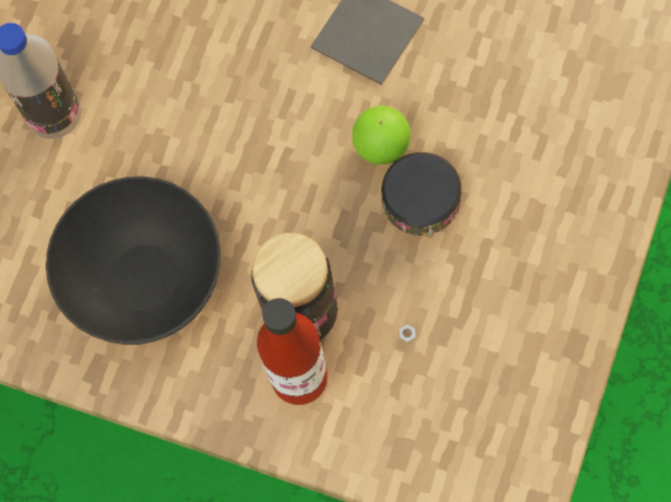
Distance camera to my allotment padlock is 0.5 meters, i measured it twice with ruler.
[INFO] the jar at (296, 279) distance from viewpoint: 1.4 meters.
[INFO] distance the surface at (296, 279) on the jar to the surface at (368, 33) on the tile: 0.4 meters.
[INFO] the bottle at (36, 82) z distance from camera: 1.5 meters.
